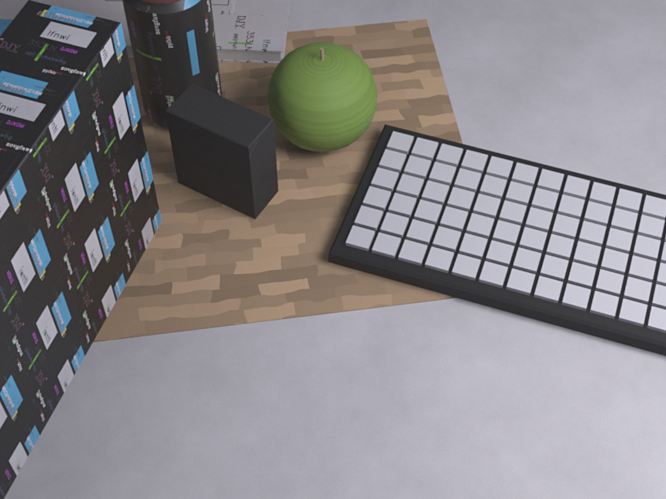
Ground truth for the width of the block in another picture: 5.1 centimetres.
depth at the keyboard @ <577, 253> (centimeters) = 73.9
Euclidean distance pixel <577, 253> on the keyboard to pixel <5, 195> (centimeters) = 38.4
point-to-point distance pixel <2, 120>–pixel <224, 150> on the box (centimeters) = 18.5
